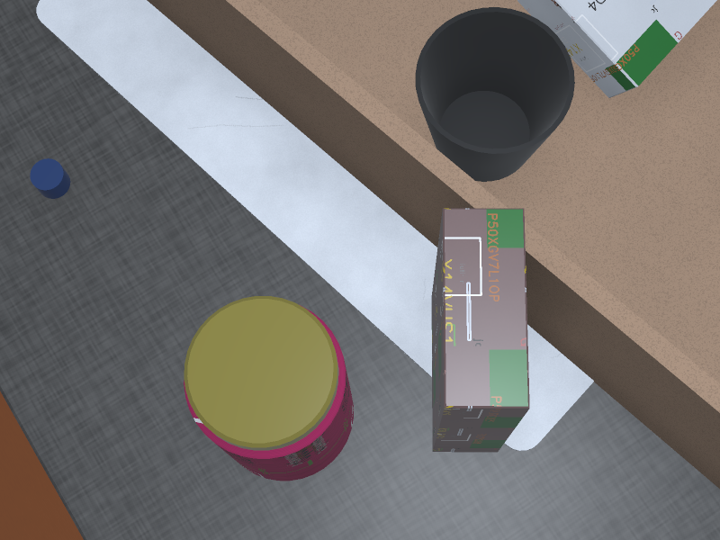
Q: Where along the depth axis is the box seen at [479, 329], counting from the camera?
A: ~53.7 cm
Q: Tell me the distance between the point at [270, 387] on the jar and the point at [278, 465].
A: ~6.3 cm
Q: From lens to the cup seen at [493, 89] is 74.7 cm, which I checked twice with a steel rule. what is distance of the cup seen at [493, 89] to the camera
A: 74.7 cm
